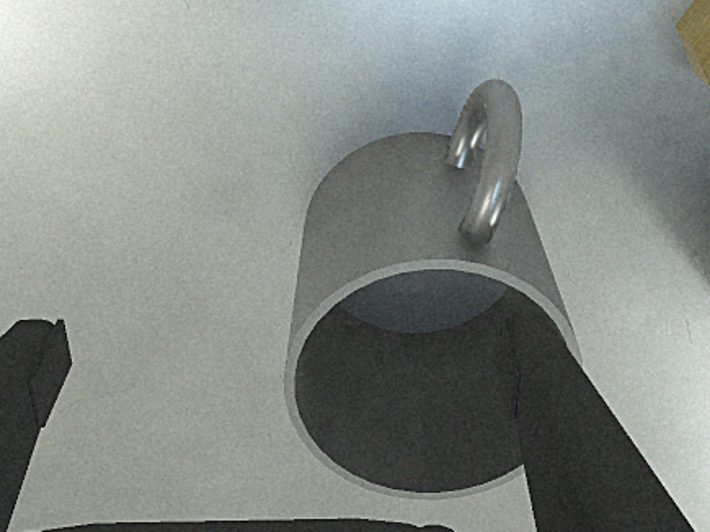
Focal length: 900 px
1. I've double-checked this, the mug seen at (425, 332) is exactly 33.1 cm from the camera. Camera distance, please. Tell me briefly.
33.1 cm.
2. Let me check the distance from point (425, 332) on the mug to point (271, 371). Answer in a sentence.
It comes to 6.2 cm.
